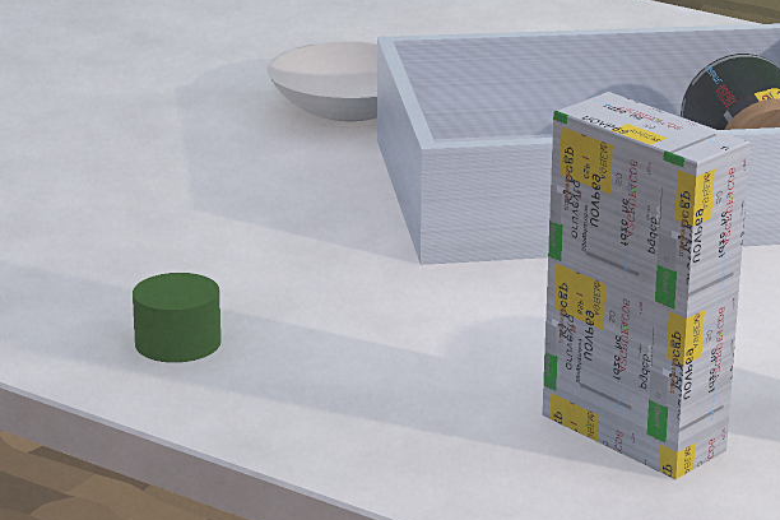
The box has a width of 10.1 cm.
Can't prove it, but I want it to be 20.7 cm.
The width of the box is 10.1 cm.
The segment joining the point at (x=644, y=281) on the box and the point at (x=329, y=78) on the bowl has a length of 56.1 cm.
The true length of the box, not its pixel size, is 17.8 cm.
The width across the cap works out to 4.5 cm.
